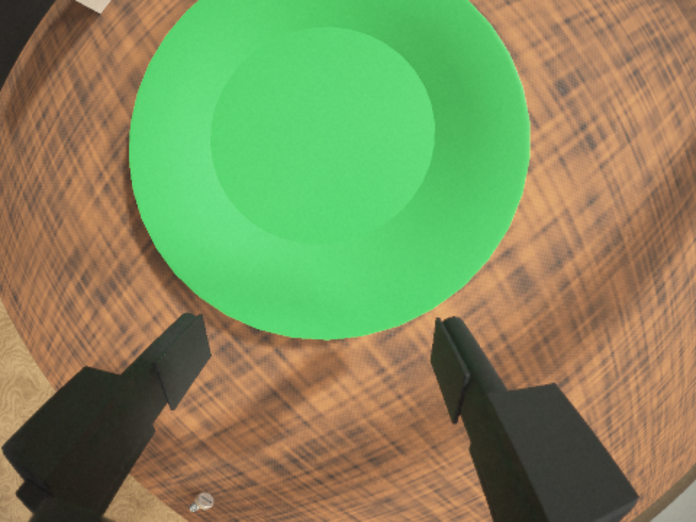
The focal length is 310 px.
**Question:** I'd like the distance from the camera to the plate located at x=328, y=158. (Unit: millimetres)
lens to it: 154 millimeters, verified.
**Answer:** 154

